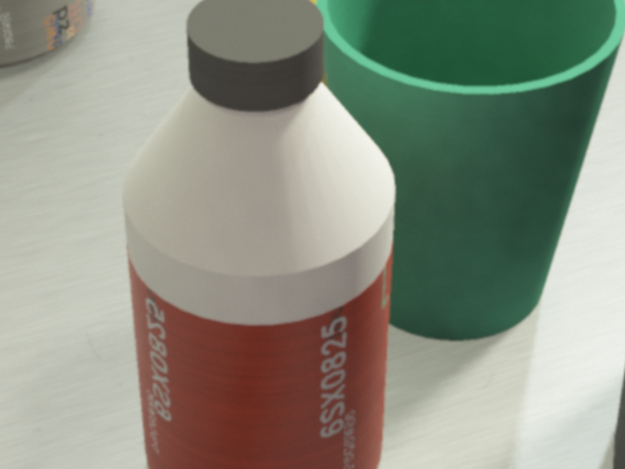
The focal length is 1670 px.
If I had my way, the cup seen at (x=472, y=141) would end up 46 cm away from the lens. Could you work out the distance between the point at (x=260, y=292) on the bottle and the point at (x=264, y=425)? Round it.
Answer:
4 cm
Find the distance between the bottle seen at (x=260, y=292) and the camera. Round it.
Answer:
37 cm
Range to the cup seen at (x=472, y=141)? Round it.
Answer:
44 cm
